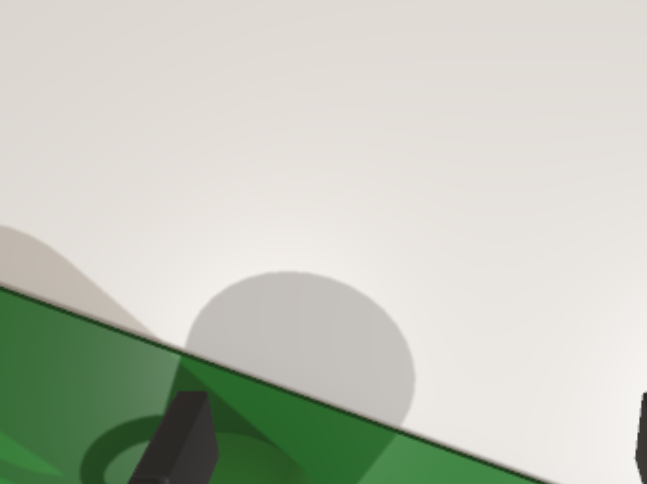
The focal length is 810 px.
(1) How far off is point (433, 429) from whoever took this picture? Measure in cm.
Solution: Somewhere near 32.9 centimeters.
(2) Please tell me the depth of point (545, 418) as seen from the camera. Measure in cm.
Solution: Roughly 31.8 centimeters from the viewpoint.
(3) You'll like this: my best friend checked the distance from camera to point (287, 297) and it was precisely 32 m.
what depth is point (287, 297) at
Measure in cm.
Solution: I think there's been a mix-up: it looks like 31.5 centimeters, not 32 m.
